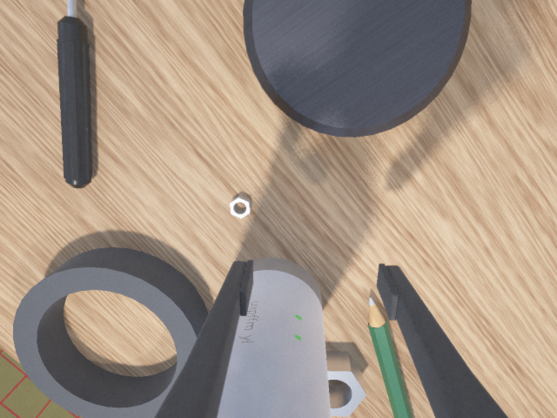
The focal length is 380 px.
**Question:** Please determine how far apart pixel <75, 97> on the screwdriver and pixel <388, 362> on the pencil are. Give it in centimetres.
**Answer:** 21.1 centimetres

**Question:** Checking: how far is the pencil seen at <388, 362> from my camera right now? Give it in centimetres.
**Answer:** 21.4 centimetres

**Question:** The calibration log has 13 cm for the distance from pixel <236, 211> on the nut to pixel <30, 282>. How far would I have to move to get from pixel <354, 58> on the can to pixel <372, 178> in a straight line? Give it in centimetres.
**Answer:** 6.7 centimetres

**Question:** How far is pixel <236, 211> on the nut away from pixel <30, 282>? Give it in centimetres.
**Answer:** 13 centimetres

